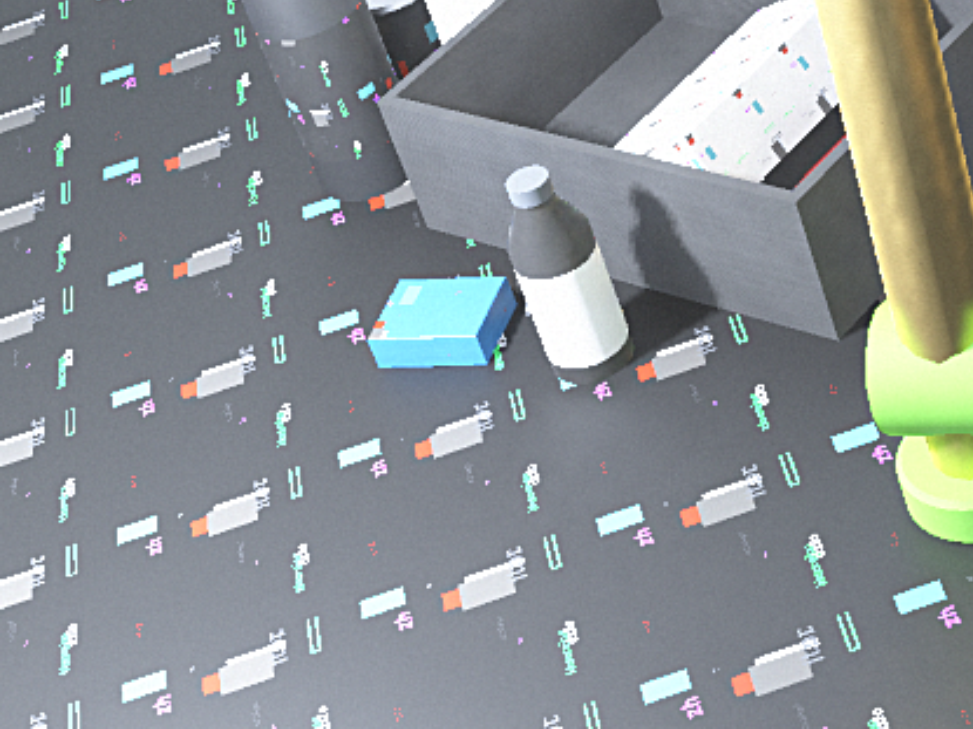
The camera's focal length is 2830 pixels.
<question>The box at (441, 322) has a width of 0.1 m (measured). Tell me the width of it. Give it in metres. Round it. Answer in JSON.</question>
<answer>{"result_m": 0.1}</answer>
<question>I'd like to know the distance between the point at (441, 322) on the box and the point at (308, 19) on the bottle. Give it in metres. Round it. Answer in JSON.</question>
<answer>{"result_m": 0.3}</answer>
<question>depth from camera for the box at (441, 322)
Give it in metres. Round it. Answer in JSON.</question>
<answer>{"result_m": 2.1}</answer>
